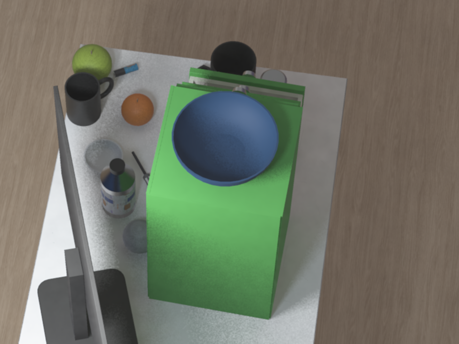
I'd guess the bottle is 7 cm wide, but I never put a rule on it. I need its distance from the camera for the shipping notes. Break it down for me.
Real size ≈ 6.6 cm
Edge pixels: (100, 189), (135, 187)
Size in the image = sqrt((135 - 100)^2 + (189 - 187)^2) = 35 px
Focal length ≈ 1940 px
Depth = focal length * real size / size in the image = 1940 * 6.6 / 35 = 365.8 cm
